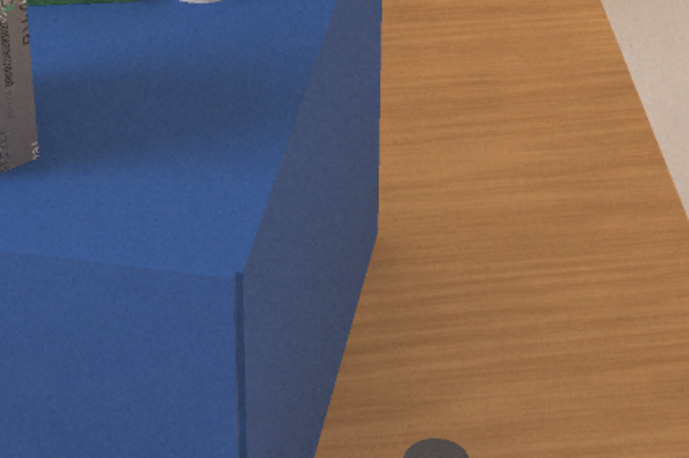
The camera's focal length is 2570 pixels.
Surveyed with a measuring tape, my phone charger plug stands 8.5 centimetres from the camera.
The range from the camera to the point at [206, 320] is 116.7 centimetres.
